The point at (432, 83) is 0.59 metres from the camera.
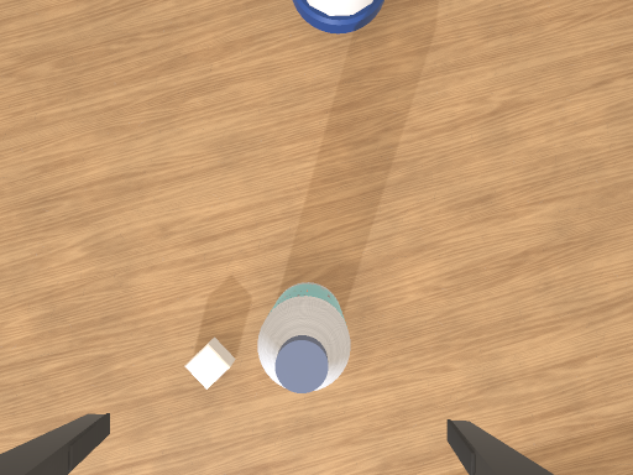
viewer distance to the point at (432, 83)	0.59 metres
